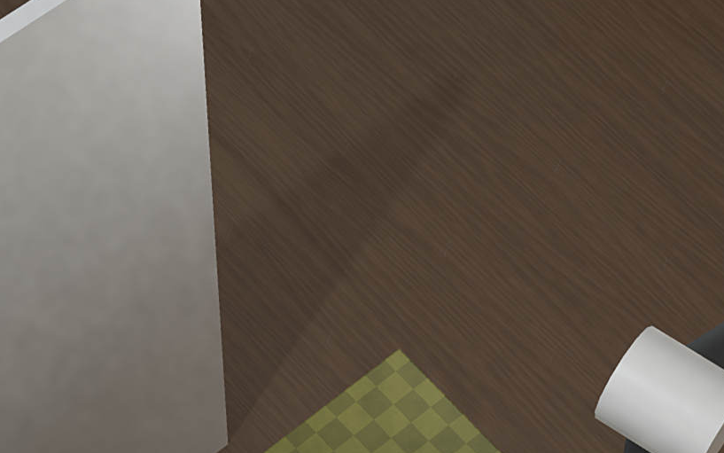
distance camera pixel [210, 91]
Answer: 3.3 m
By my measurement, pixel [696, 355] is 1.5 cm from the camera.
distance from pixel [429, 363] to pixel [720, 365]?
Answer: 1.6 m
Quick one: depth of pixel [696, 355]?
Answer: It looks closer to 1.5 m, so I'd double-check that 1.5 cm.
